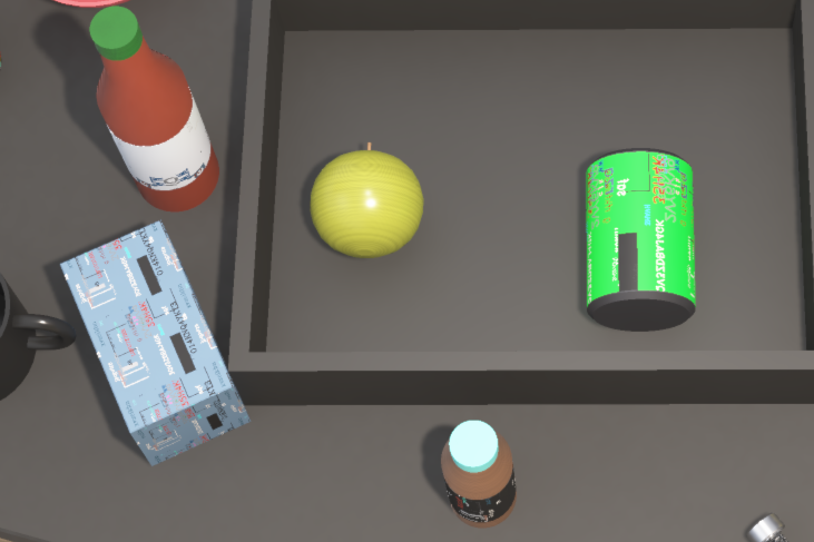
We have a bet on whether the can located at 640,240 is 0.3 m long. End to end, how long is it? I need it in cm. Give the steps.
Depth ~ 153.9 cm
Edges: (641, 148), (641, 331)
Apparent size = 331 - 148 = 183 px
Focal length ~ 2250 px
Real size = depth * apparent size / focal length = 153.9 * 183 / 2250 = 12.5 cm
